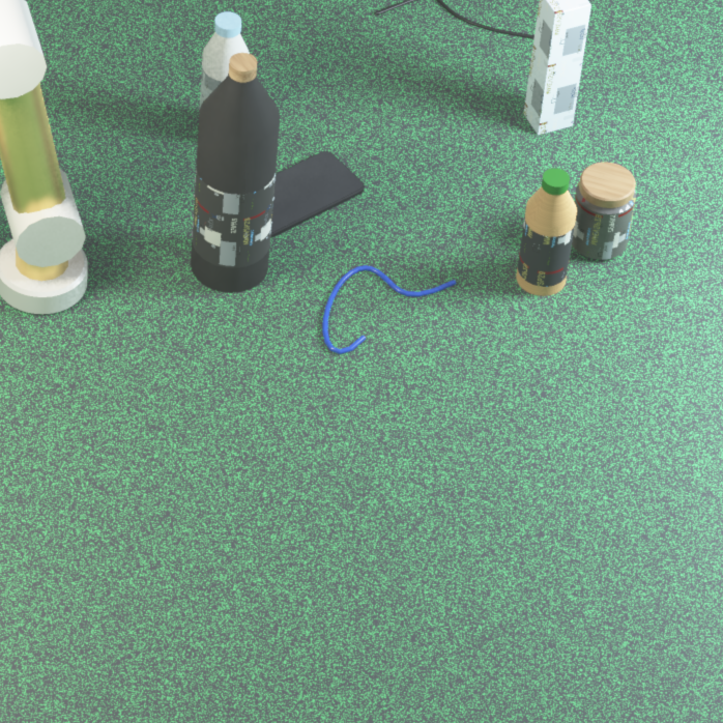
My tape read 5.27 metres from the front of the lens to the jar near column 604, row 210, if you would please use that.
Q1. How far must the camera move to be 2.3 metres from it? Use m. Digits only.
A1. 2.97

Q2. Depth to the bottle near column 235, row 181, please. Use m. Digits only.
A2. 5.1

